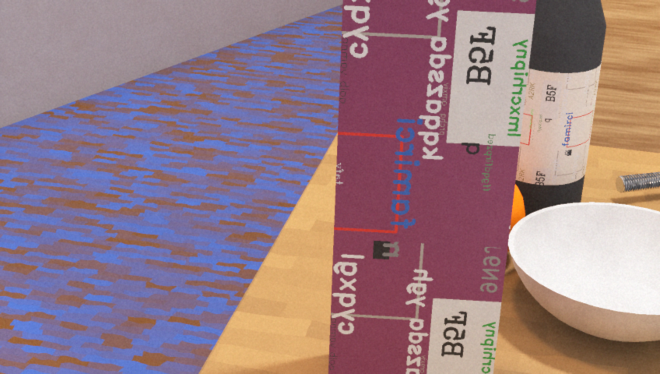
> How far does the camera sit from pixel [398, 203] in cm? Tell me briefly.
Close to 47.6 centimeters.
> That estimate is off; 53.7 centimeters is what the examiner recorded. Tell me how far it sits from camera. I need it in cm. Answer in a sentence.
No need to estimate: it's 53.7 centimeters.
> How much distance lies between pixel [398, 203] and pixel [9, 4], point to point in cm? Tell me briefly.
Straight line: 309.4 centimeters.
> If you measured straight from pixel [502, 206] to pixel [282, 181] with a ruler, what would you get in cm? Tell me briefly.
269.9 centimeters
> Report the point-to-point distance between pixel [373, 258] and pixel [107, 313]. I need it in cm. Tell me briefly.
Straight line: 209.2 centimeters.
